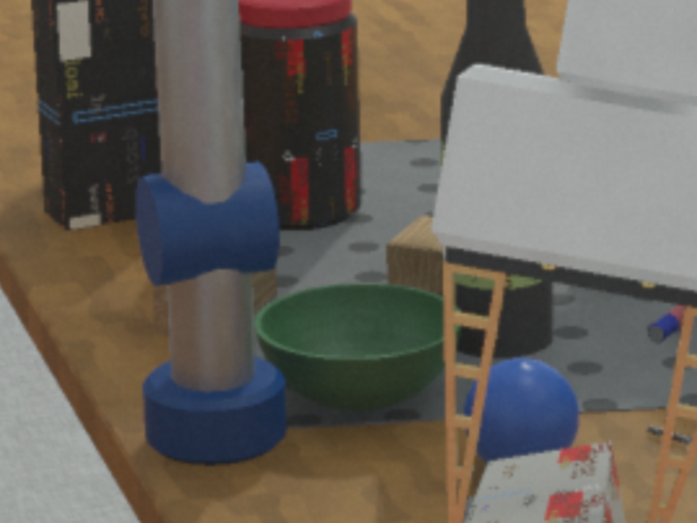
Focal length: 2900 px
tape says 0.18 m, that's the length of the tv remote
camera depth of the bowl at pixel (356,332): 1.56 m
